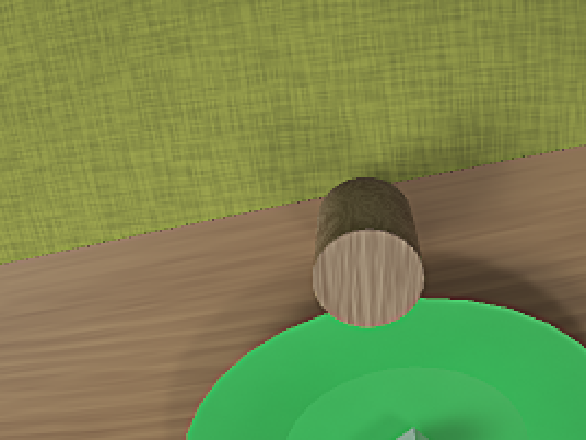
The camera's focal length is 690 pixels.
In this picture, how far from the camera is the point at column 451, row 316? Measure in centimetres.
23.8 cm.
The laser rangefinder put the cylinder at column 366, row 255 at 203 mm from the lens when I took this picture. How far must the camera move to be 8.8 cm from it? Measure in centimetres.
11.5 cm.
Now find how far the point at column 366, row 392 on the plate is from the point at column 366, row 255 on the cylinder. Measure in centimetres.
9.2 cm.
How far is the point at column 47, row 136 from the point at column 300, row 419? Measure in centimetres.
15.3 cm.
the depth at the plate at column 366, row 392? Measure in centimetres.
27.3 cm.
